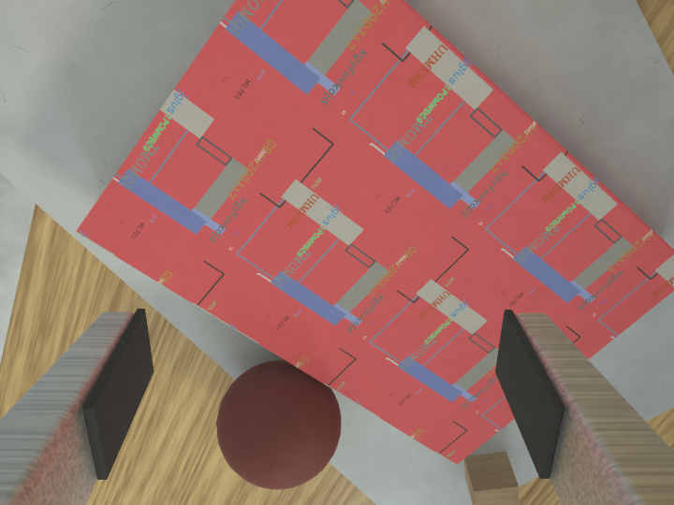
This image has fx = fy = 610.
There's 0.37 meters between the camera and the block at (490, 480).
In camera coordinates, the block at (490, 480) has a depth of 0.37 meters.
